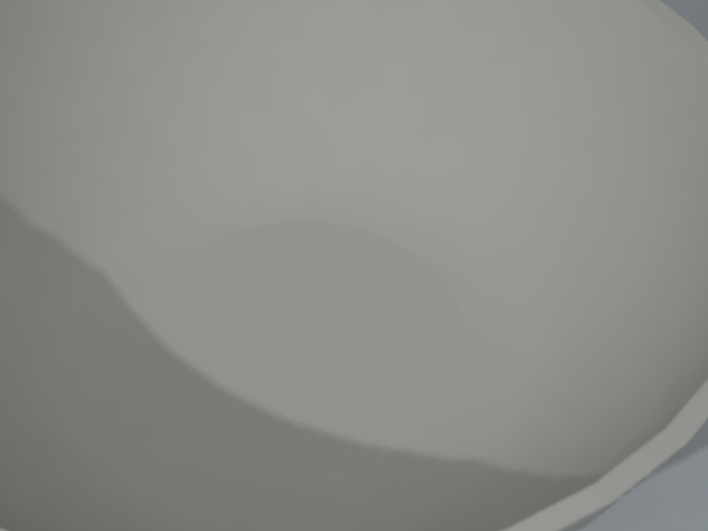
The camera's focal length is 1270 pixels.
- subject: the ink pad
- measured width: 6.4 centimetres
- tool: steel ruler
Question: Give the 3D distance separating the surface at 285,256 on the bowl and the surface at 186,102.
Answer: ~3.6 centimetres.

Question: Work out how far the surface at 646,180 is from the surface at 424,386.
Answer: ~4.9 centimetres.

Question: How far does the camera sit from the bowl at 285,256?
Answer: ~22.9 centimetres.

